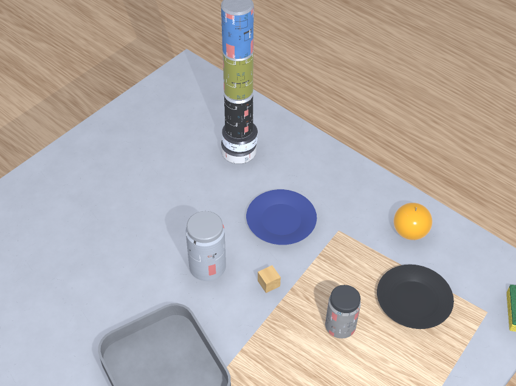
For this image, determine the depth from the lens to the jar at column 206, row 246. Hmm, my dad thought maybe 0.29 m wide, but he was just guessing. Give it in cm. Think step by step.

Physical size ≈ 7.7 cm
Opposite edges: (187, 246), (225, 245)
Size in pixels = sqrt((225 - 187)^2 + (246 - 245)^2) = 38 px
Focal length ≈ 780 px
Distance from the camera = focal length * physical size / size in pixels = 780 * 7.7 / 38 = 158.1 cm
